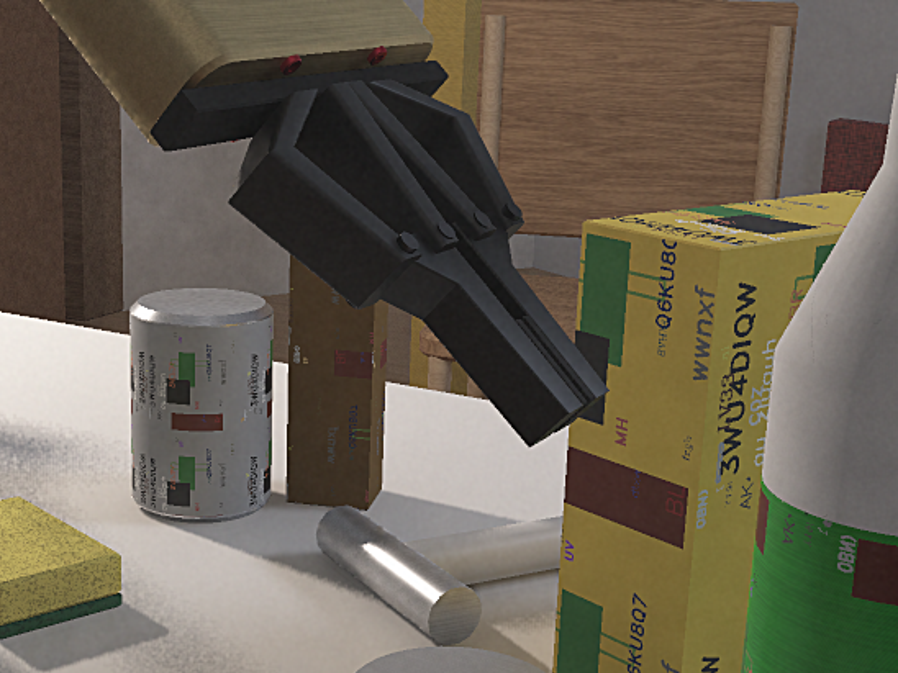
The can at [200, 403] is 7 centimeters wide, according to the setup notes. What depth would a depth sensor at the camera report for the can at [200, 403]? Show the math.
True size ≈ 7.0 cm (from the question)
Edges: (131, 406), (271, 406)
Size in the image = 271 − 131 = 140 px
Focal length ≈ 1540 px
Depth = focal length × true size / size in the image = 1540 × 7.0 / 140 = 77.0 cm
